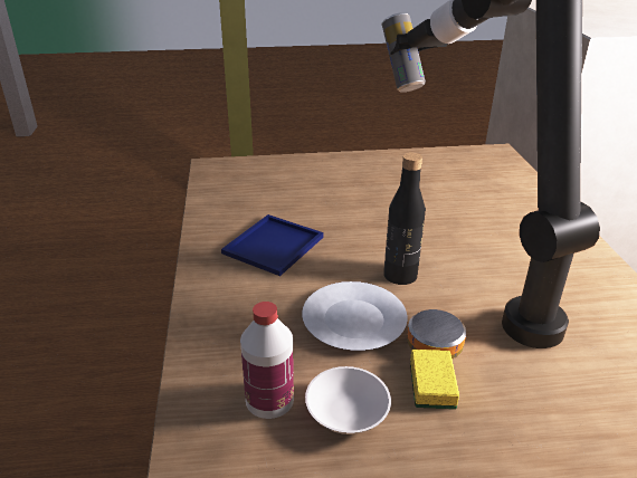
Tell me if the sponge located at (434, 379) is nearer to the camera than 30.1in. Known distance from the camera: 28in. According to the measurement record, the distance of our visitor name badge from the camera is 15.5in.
Yes
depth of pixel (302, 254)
~38.1in
